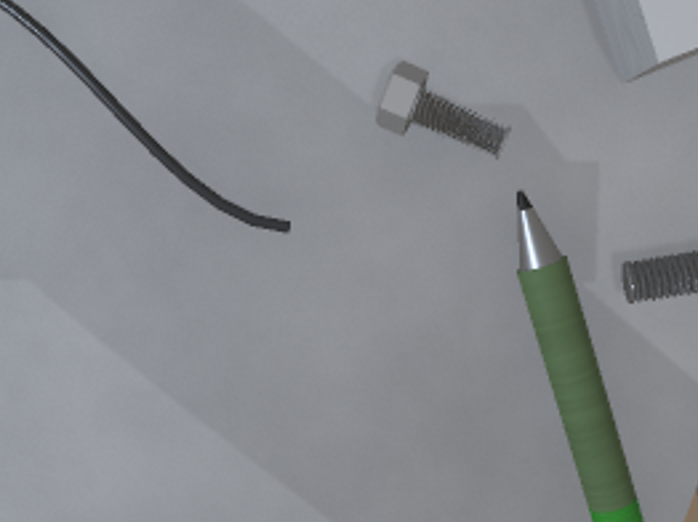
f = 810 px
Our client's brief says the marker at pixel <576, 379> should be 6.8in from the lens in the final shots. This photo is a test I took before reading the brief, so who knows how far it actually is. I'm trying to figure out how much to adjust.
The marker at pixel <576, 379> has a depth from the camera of 8.4in.
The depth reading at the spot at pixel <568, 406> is 8.5in.
